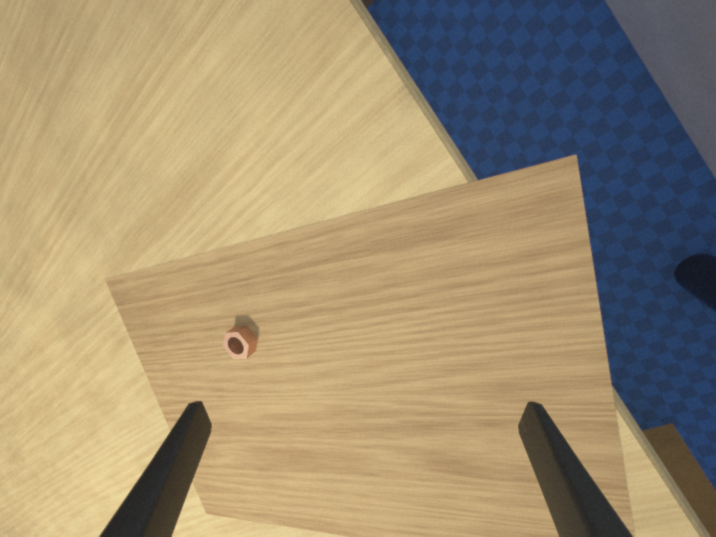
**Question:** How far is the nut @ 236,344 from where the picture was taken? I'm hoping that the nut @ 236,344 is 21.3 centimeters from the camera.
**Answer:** ~24.4 centimeters

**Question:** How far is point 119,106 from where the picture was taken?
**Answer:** ~22.7 centimeters

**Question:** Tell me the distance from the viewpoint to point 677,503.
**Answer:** ~17.2 centimeters

